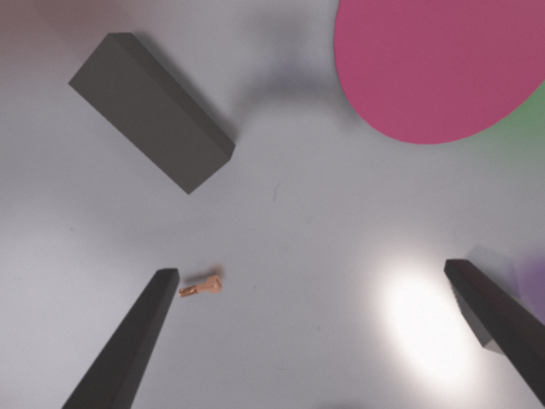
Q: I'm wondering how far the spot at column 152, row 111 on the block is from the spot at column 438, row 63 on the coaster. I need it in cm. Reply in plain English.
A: Measured point to point, the spot at column 438, row 63 on the coaster and the spot at column 152, row 111 on the block are 13 cm apart.
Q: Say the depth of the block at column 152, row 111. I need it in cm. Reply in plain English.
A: The range from the camera to the block at column 152, row 111 is 14 cm.
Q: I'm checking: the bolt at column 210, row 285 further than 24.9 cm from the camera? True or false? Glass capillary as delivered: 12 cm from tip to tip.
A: False
